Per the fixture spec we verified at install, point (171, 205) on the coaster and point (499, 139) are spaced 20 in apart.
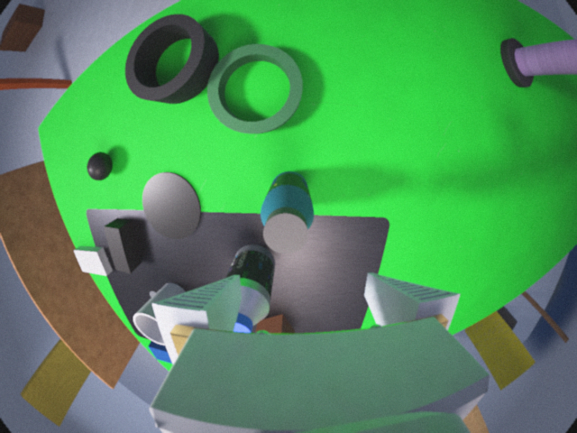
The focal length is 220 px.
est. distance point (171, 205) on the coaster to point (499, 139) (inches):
20
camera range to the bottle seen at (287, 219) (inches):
5.6
